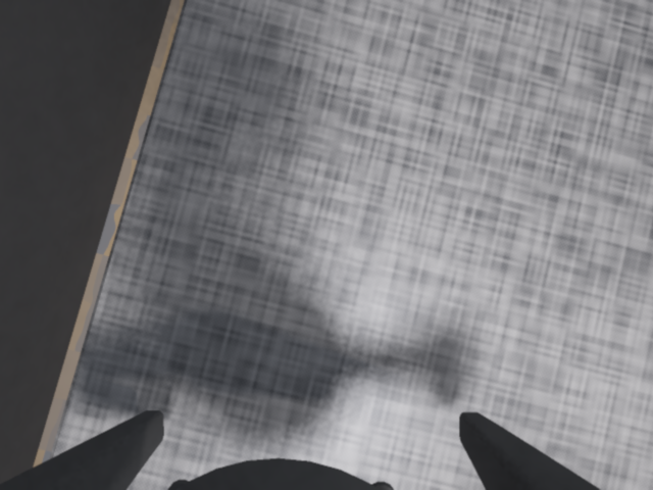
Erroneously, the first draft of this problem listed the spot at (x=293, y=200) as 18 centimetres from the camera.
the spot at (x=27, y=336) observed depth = 61.9 centimetres.
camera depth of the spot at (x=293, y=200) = 17.1 centimetres.
